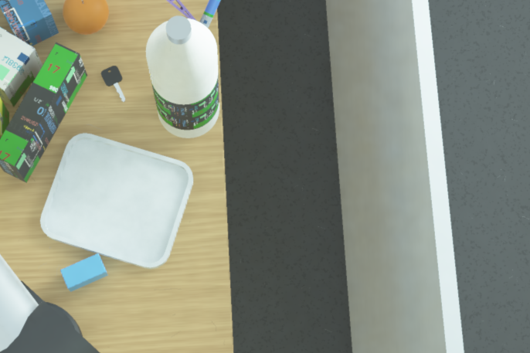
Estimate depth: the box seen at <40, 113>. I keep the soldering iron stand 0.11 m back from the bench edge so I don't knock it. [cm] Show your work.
Real span: about 19.0 cm
Edges: (6, 172), (75, 51)
Apparent span = sqrt((75 - 6)^2 + (172 - 51)^2) = 139 px
Focal length: about 1160 px
Depth = focal length * real span / apparent span = 1160 * 19.0 / 139 = 158.6 cm
